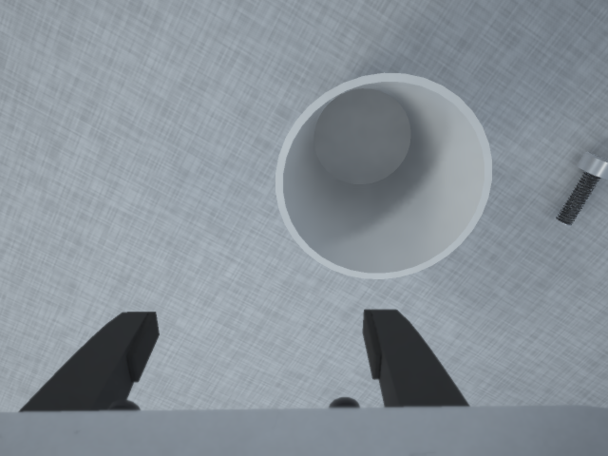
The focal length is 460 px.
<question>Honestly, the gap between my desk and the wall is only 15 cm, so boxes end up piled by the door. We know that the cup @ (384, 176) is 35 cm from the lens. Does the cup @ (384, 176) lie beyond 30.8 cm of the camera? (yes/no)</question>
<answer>yes</answer>
